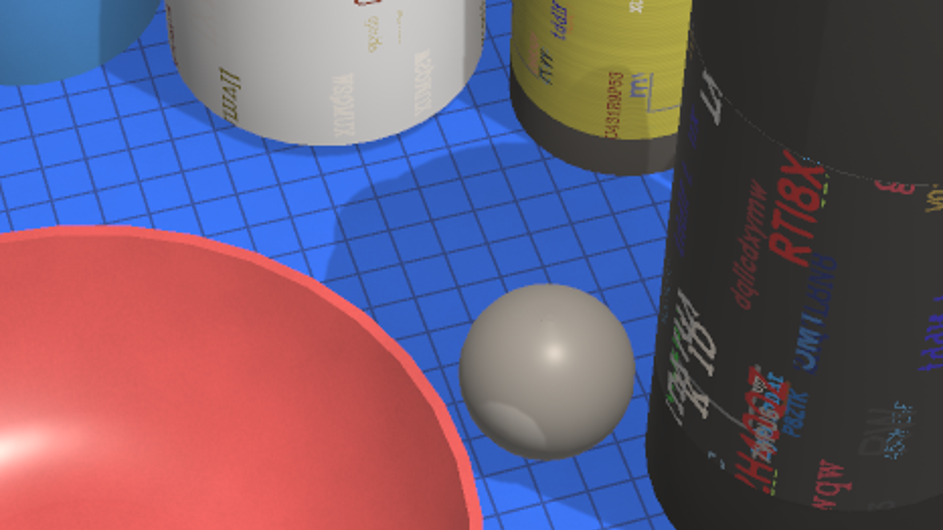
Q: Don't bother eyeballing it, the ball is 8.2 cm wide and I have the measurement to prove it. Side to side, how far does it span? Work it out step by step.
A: Real size = 8.2 cm, as given
No estimate is needed, so the answer is 8.2 cm.
